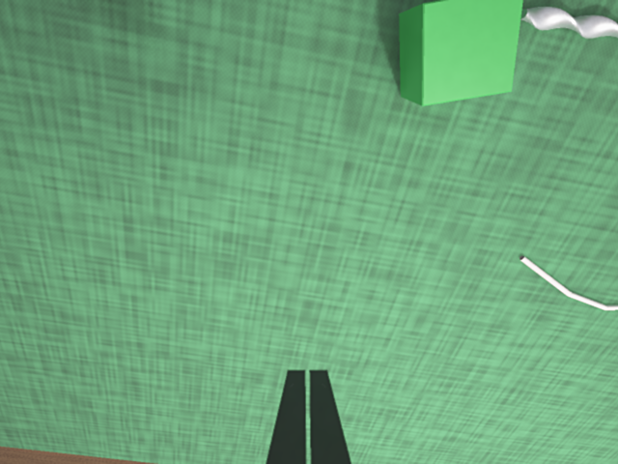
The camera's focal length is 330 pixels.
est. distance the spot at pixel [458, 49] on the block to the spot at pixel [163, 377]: 301 millimetres.
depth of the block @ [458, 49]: 134 millimetres.
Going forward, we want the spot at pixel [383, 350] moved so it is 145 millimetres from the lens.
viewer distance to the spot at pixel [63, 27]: 159 millimetres.
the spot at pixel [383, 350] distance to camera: 263 millimetres.
